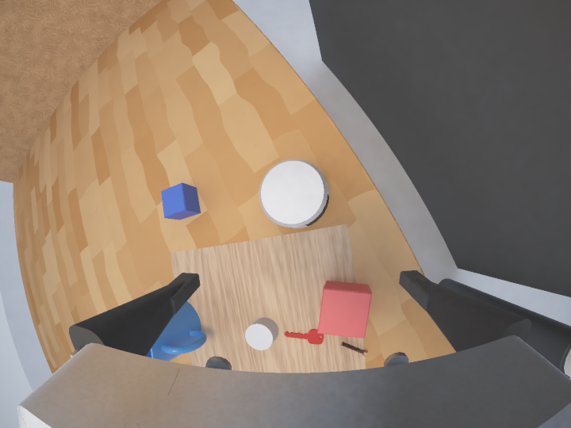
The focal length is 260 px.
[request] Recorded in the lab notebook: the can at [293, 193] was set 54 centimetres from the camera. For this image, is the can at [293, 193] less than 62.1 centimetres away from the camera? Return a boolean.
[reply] True
